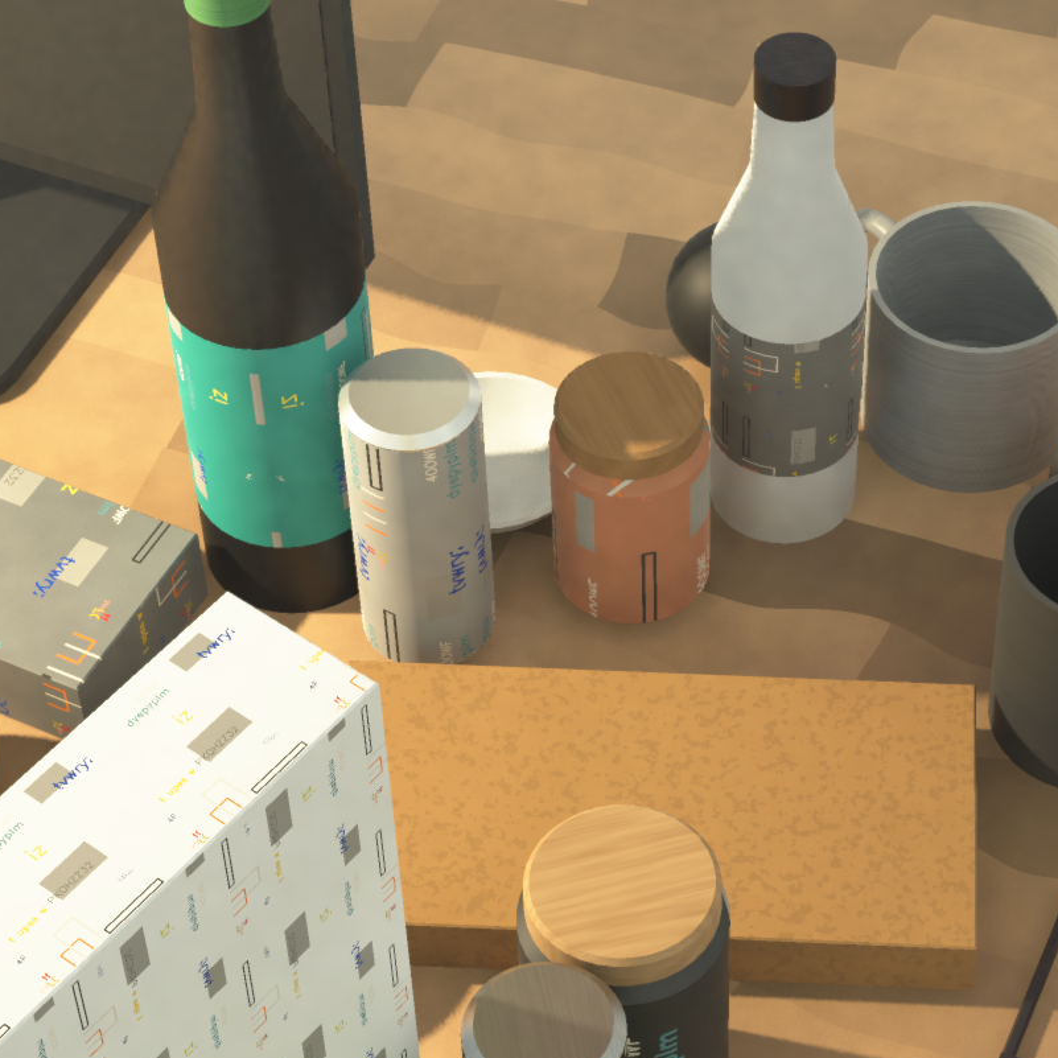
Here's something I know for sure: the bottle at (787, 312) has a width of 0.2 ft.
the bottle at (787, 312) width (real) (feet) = 0.2
